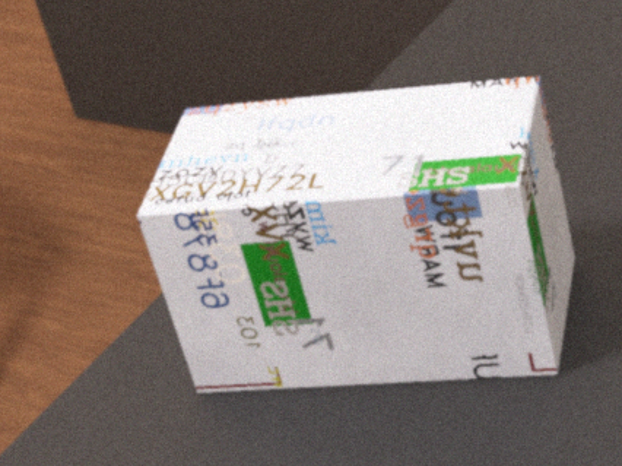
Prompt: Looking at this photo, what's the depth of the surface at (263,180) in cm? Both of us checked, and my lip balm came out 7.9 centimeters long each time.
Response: 61.6 centimeters

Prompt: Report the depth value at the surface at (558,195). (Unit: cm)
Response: 64.8 centimeters

